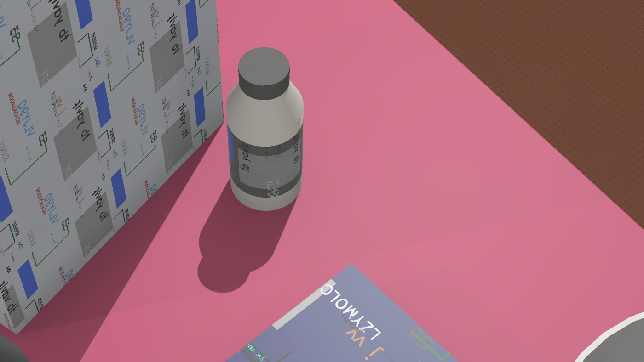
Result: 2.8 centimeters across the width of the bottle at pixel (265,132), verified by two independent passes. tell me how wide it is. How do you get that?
True size ≈ 2.8 cm (as stated)
Answer: 2.8 cm
